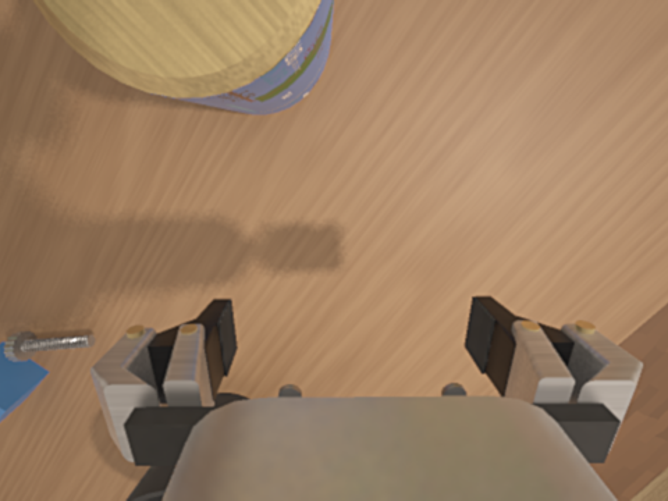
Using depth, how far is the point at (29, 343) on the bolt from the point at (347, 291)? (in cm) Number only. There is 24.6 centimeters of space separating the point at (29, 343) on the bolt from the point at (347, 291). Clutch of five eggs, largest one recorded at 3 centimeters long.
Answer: 24.6
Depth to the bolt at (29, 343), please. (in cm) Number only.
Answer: 25.1
